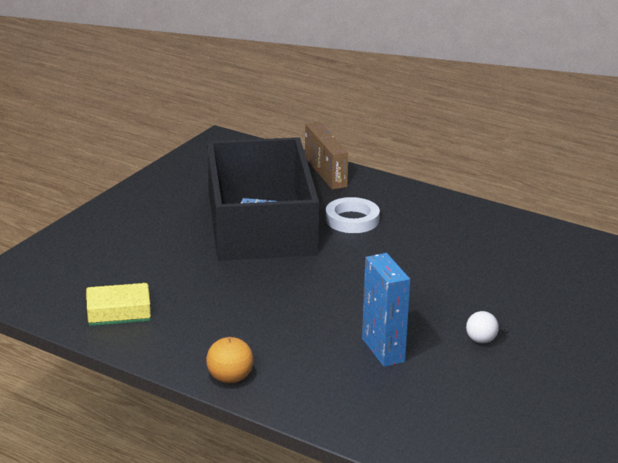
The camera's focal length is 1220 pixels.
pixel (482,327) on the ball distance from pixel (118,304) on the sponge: 2.1 feet
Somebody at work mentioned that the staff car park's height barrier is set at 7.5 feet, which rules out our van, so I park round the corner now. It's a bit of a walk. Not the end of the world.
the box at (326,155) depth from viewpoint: 8.8 feet
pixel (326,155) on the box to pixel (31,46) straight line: 12 feet
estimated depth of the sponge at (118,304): 7.2 feet
